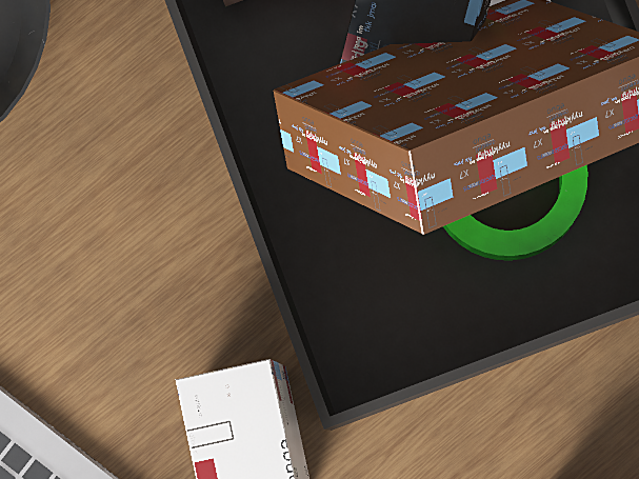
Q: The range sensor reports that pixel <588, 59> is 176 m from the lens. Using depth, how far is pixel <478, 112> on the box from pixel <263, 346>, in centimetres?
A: 32 cm
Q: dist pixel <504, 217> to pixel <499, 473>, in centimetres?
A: 18 cm
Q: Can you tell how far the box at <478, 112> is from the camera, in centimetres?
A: 171 cm
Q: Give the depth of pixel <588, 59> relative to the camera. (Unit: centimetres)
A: Roughly 176 cm. The 176 m figure must have the wrong number or unit.
